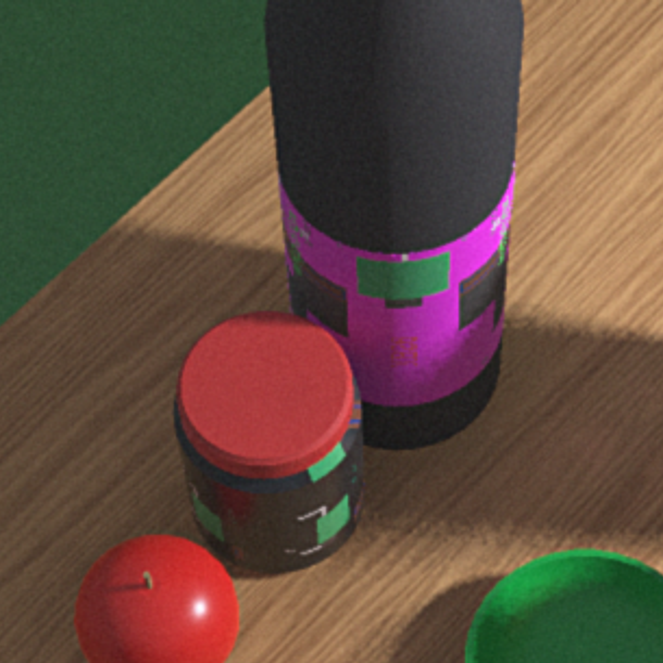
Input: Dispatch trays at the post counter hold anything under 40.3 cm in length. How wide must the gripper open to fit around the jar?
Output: 7 cm
